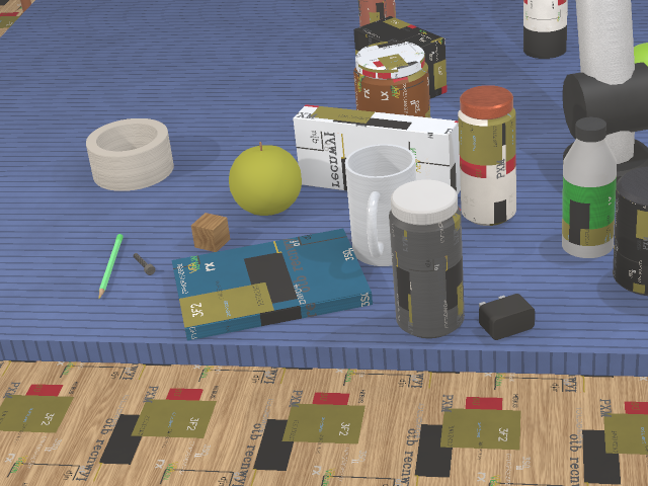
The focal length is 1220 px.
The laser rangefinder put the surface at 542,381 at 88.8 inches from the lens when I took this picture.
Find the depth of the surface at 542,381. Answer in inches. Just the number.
88.8

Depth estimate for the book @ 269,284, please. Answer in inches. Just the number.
44.1

